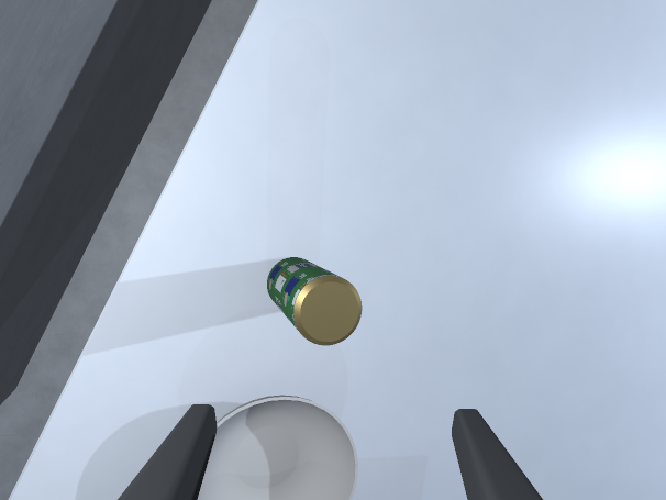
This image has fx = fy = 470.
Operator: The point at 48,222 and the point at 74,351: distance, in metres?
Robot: A string stretched from the point at 48,222 to the point at 74,351 would measure 0.503 m.
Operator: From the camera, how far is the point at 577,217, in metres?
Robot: Along the camera's viewing axis, the point at 577,217 is 0.567 m out.
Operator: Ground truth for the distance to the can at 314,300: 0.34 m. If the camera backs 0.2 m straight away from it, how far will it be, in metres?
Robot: Going by the figure you gave, it's 0.54 m.
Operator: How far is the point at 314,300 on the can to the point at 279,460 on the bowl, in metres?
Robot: The straight-line distance between the point at 314,300 on the can and the point at 279,460 on the bowl is 0.233 m.
